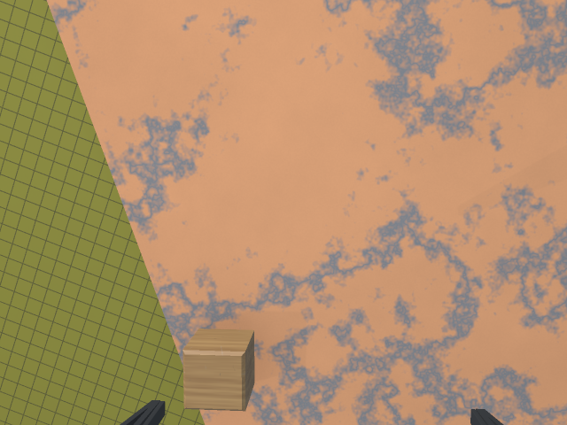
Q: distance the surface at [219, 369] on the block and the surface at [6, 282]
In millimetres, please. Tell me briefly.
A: Roughly 132 mm.
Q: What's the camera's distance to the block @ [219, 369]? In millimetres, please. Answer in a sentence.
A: The depth is 212 mm.
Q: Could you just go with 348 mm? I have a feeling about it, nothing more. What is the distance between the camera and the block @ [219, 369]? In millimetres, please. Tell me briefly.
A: 212 mm, roughly.
